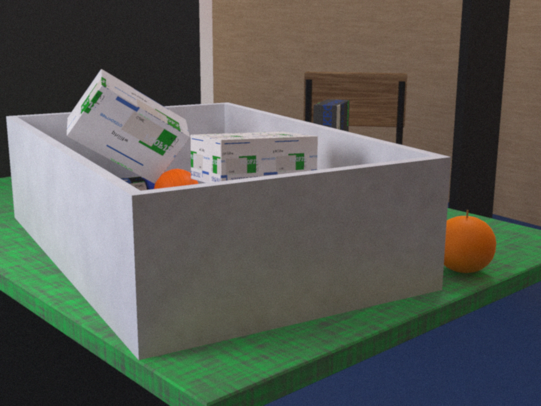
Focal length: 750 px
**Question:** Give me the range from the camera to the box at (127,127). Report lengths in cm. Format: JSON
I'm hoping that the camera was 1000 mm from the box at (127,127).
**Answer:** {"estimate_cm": 117.5}

